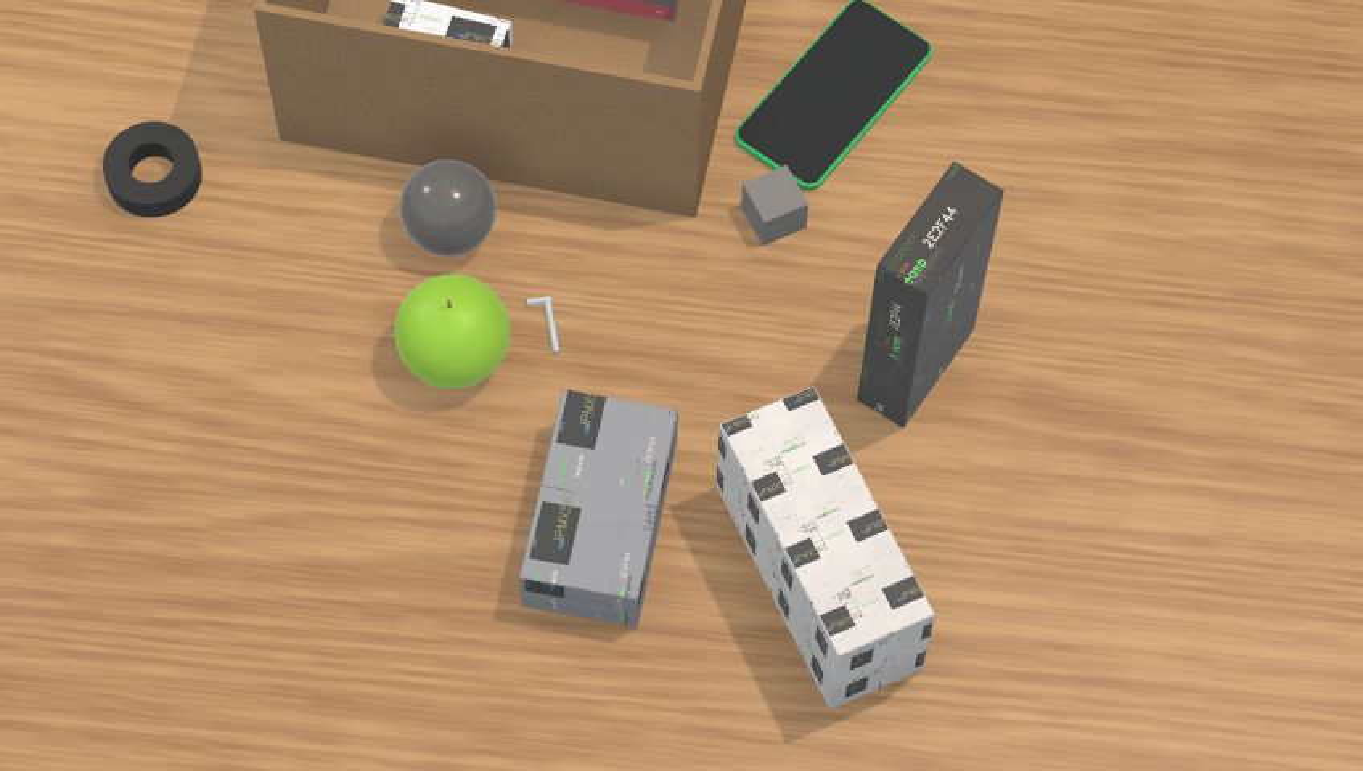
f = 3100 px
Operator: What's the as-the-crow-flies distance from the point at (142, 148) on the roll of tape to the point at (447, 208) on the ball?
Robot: 0.24m.
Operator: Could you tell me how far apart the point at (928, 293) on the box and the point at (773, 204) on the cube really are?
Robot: 0.24m.
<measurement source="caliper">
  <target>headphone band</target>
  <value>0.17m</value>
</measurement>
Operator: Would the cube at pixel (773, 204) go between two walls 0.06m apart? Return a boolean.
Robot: True
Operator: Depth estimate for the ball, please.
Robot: 2.1m.
